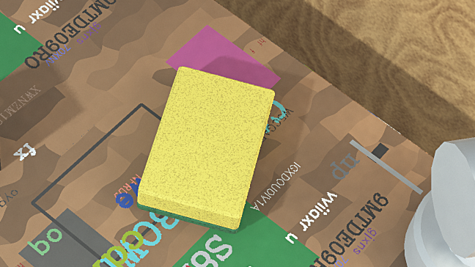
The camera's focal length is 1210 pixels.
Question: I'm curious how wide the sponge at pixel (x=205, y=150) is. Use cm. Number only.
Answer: 7.3

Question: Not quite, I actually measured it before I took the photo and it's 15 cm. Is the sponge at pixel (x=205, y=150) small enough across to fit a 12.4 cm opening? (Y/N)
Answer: N

